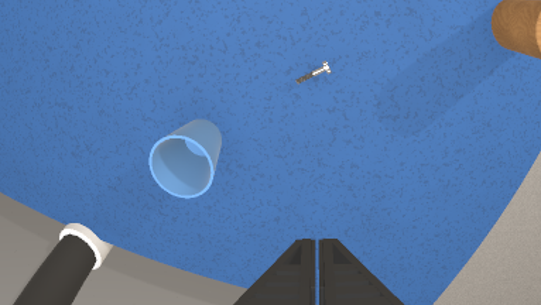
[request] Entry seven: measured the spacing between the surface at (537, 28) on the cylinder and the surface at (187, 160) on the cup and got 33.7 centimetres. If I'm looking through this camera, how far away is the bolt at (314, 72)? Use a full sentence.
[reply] The range from the camera to the bolt at (314, 72) is 28 centimetres.
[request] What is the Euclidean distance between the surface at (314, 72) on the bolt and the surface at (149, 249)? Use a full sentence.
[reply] Measured point to point, the surface at (314, 72) on the bolt and the surface at (149, 249) are 31.1 centimetres apart.
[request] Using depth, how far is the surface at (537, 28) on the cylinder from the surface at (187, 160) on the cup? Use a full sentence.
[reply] The vector from the surface at (537, 28) on the cylinder to the surface at (187, 160) on the cup has a length of 33.7 centimetres.
